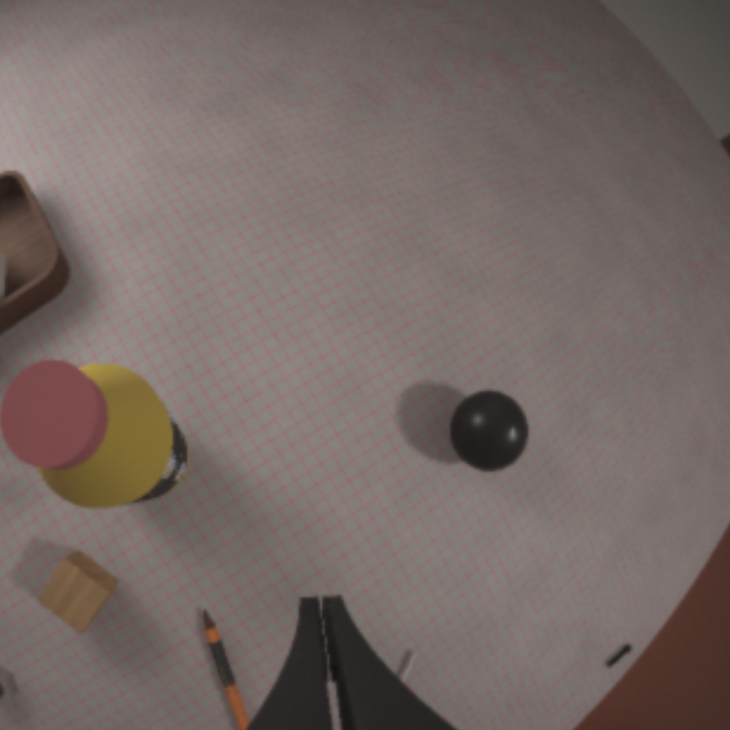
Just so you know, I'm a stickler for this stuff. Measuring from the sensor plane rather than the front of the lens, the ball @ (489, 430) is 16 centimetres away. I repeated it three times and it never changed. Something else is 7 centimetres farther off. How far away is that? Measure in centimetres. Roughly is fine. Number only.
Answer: 23
